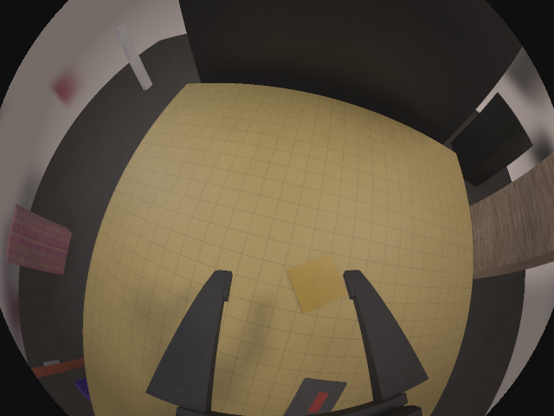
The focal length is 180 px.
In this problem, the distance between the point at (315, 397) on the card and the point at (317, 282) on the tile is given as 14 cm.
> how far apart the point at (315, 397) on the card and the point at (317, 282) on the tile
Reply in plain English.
I get 14 cm.
